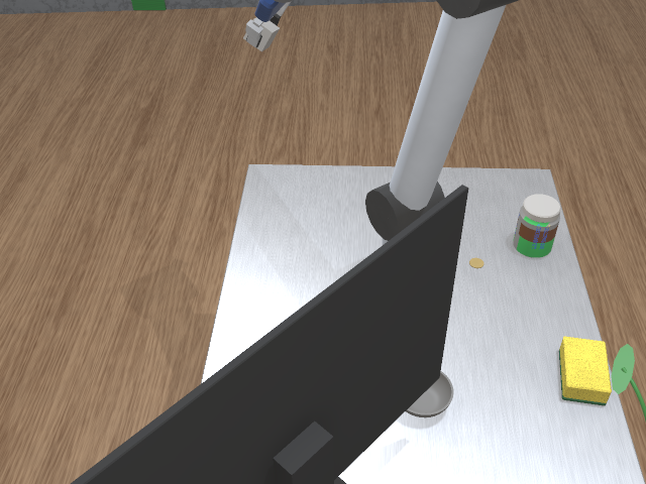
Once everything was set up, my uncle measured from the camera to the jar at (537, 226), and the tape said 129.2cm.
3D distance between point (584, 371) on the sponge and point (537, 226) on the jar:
29.7cm
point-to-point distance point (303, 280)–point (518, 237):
41.6cm
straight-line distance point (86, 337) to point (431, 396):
132cm
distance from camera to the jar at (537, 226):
129.2cm
